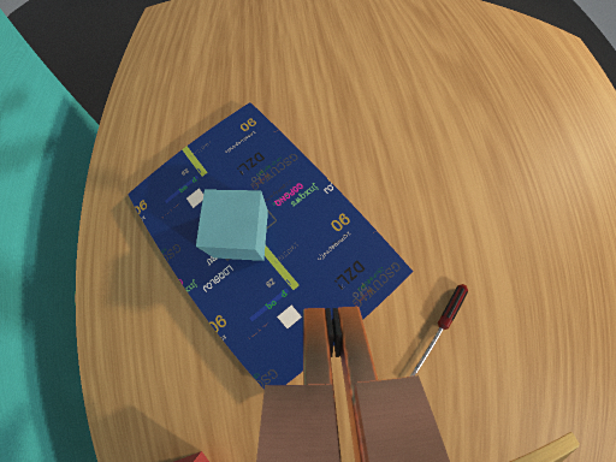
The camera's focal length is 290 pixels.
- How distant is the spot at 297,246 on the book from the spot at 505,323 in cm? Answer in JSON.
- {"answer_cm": 21.9}
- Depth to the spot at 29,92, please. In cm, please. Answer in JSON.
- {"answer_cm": 37.1}
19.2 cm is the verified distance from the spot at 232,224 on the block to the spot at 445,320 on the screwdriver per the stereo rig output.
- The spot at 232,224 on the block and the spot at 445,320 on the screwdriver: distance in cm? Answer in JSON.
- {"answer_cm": 19.2}
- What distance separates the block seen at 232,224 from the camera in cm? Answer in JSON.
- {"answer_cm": 20}
